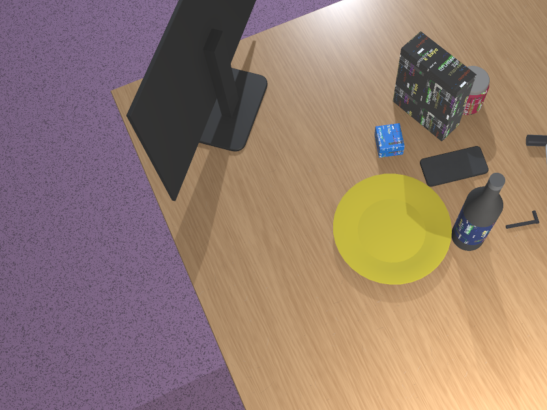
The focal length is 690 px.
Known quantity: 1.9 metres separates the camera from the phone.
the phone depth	1.9 metres.
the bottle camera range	1.61 metres.
